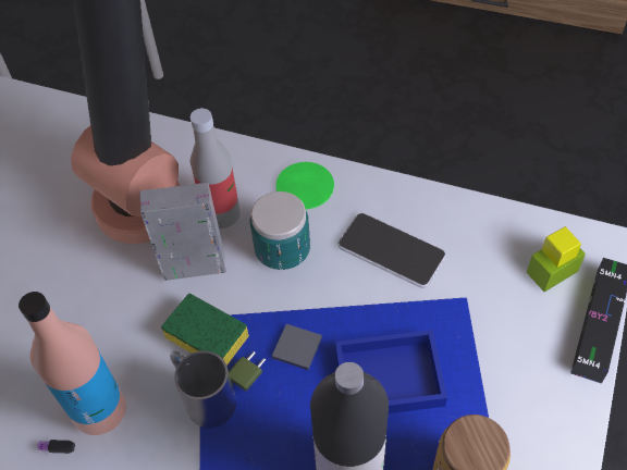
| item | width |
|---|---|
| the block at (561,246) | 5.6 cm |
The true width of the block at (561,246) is 5.6 cm.
